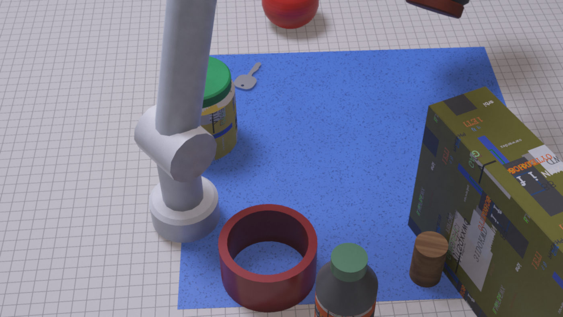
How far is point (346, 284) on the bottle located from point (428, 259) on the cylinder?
Approximately 11.7 centimeters.

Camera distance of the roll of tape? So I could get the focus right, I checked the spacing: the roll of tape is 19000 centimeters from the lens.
About 76.4 centimeters, going by the photo. Is 19000 centimeters a typo?

